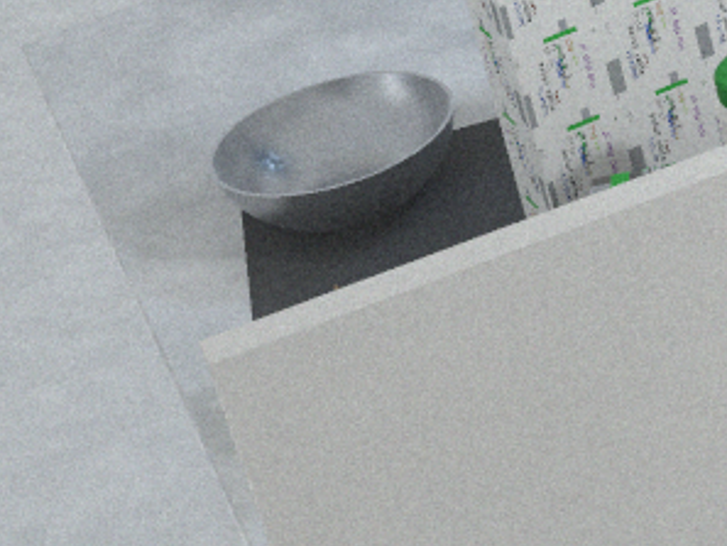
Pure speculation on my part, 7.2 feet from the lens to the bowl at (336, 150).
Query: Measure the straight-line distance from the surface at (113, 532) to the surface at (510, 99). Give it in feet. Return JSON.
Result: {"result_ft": 5.4}
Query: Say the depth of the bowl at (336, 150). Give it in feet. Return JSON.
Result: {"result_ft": 6.3}
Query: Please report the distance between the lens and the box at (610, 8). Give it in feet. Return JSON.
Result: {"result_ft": 5.5}
